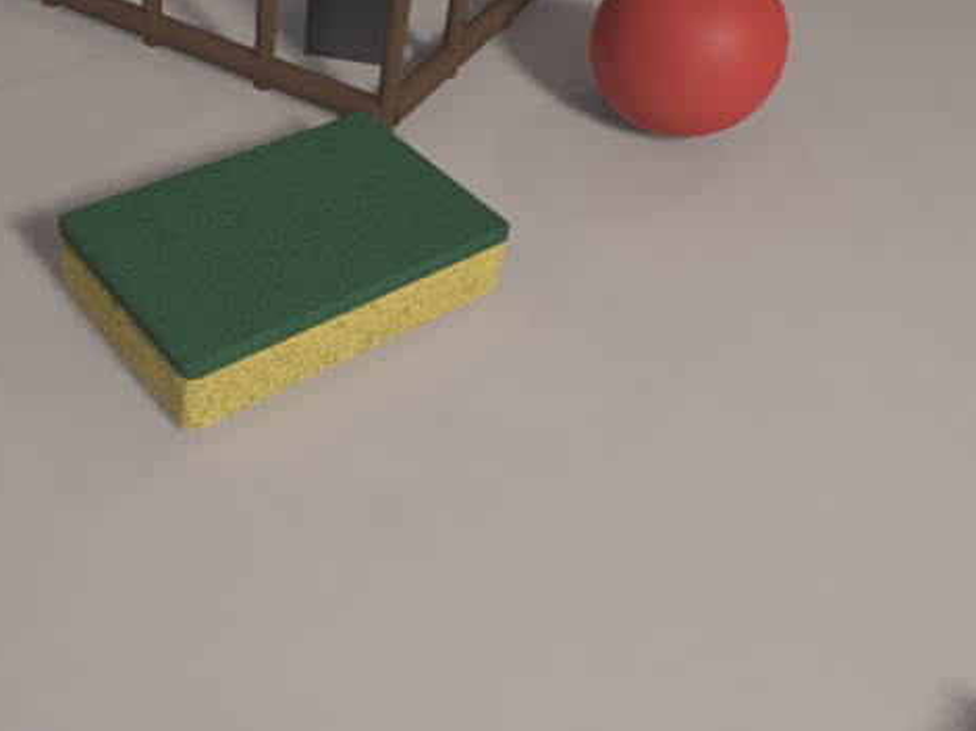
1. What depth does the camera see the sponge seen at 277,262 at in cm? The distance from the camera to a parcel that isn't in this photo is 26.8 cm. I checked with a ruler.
It's about 29.8 cm away.
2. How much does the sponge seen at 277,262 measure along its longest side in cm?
Looks like 10.8 cm.
